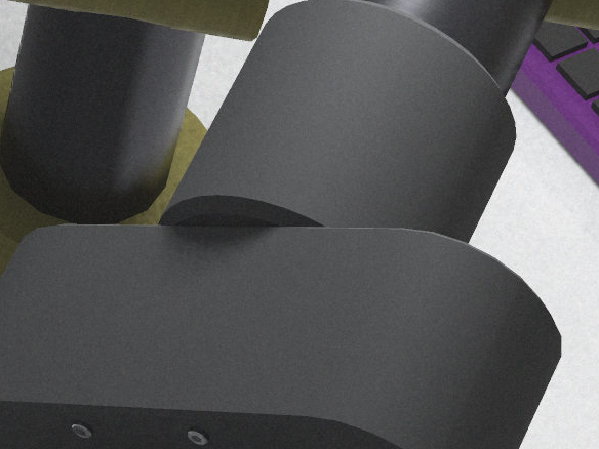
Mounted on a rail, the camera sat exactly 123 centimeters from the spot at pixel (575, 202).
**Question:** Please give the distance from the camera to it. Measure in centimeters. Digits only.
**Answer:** 123

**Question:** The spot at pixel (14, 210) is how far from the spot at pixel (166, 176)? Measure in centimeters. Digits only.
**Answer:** 4.8

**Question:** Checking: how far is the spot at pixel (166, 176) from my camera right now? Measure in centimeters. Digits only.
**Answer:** 114.6

